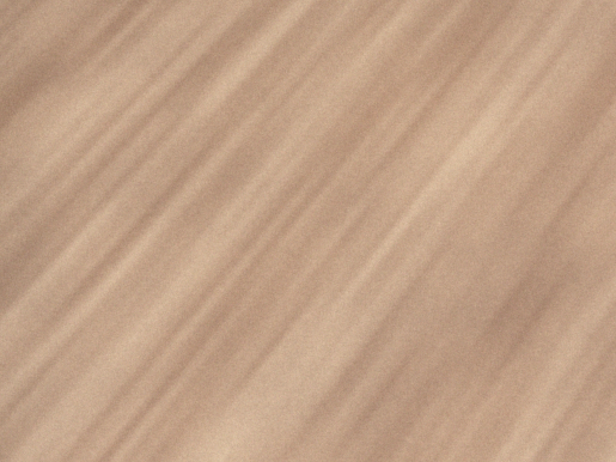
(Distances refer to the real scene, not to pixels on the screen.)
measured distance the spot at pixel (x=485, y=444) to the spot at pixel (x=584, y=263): 4.3 centimeters
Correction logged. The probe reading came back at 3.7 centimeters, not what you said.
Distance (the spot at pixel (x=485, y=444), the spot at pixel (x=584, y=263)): 3.7 centimeters
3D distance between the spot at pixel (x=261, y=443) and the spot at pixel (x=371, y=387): 1.8 centimeters
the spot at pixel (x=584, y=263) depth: 30.4 centimeters
